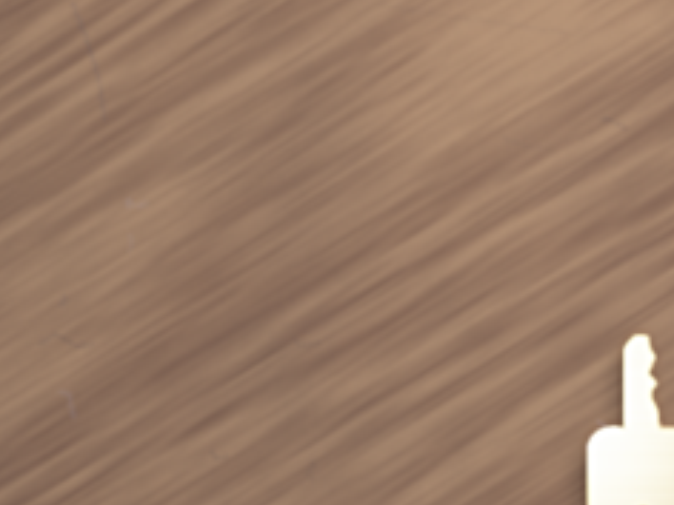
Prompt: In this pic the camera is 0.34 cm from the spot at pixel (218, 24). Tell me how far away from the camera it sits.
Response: About 0.336 m, going by the photo. Is 0.34 cm a typo?

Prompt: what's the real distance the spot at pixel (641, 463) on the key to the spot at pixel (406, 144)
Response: Just about 0.097 m.

